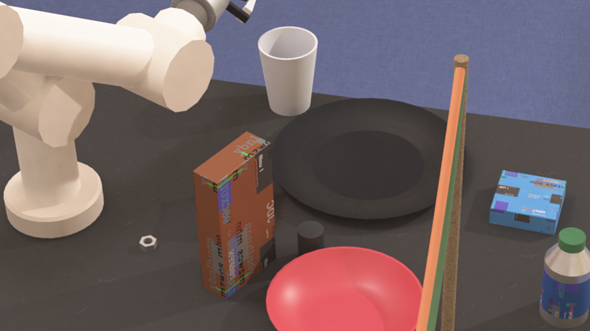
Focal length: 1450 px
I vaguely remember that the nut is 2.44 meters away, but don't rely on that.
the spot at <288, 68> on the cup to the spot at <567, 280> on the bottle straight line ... 0.52 meters
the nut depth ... 1.83 meters
